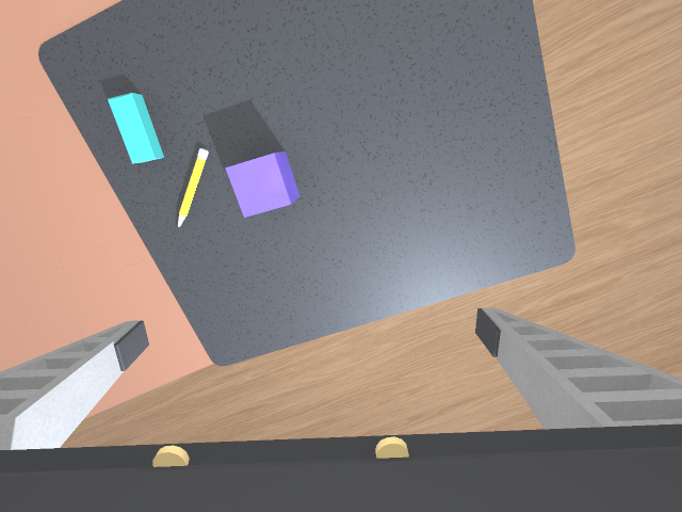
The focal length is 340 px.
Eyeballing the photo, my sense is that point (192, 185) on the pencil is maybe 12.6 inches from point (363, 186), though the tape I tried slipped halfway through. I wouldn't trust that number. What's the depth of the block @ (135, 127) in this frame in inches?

11.7

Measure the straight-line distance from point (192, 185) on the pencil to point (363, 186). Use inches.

6.4

